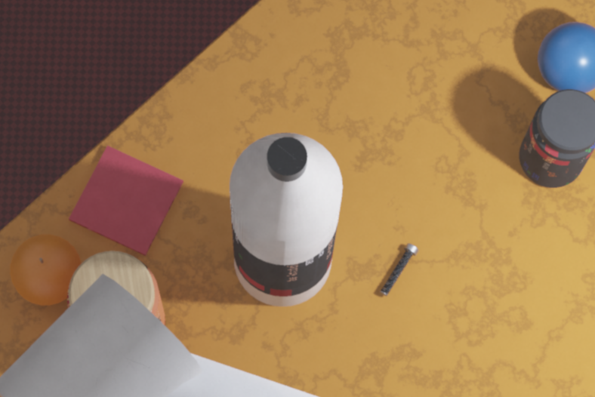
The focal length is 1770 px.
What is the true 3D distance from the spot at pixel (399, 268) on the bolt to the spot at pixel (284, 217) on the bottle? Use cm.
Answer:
27 cm
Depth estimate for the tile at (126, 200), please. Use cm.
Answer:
161.1 cm
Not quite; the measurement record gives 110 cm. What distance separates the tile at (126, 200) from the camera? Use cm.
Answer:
110 cm
